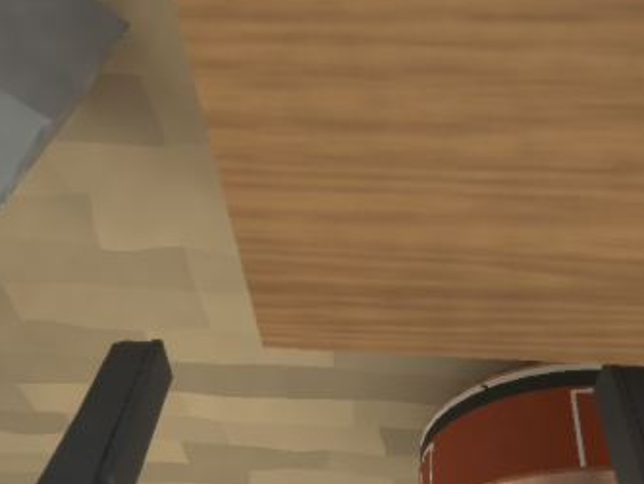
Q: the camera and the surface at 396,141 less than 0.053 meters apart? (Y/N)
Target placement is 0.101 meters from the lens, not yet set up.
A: N
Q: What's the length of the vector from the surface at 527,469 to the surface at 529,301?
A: approx. 0.055 meters
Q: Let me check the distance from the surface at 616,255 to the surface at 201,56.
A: approx. 0.057 meters
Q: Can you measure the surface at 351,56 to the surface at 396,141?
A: approx. 0.012 meters
